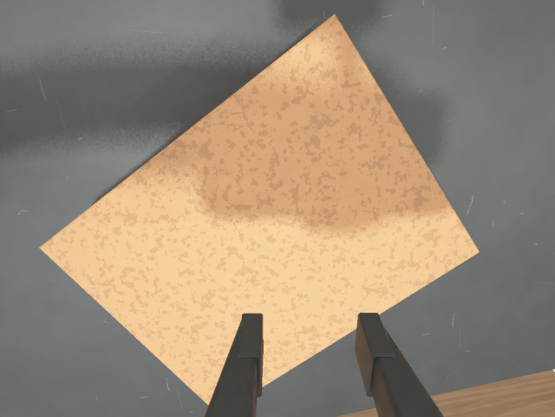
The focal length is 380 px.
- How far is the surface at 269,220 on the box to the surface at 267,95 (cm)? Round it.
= 7
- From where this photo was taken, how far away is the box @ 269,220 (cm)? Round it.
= 22
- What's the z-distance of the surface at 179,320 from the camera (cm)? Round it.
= 24
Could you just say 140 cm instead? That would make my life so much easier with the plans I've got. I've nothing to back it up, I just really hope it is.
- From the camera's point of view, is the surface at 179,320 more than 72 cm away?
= No.
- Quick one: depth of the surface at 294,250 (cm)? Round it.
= 23
